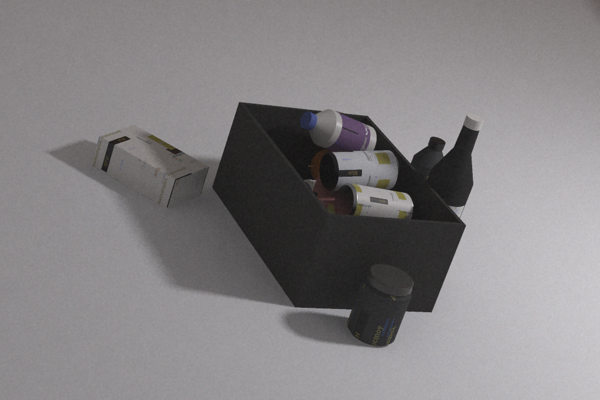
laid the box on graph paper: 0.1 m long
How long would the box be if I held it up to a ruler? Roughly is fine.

0.1 m

